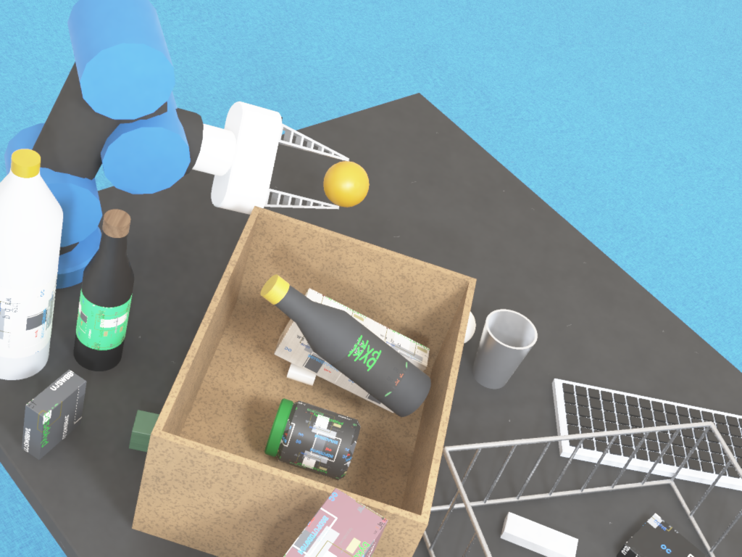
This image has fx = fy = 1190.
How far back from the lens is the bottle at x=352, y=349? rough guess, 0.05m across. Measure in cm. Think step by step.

Physical size ≈ 5.9 cm
Opposite edges: (328, 363), (359, 322)
Apparent size = √((359 − 328)² + (363 − 322)²) = 51 px
Distance = focal length × physical size ÷ apparent size = 1190 × 5.9 ÷ 51 = 137.7 cm
